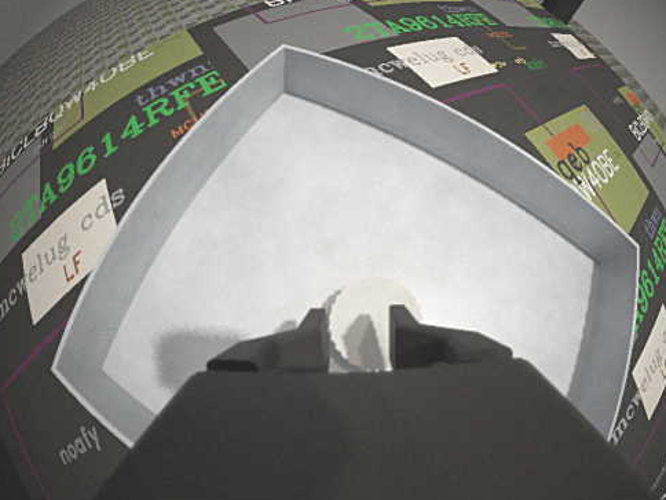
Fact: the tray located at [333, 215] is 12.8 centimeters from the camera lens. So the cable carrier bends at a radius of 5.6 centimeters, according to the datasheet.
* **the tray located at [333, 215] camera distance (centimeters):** 12.8
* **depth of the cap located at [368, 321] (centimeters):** 9.9
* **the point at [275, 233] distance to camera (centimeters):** 12.4
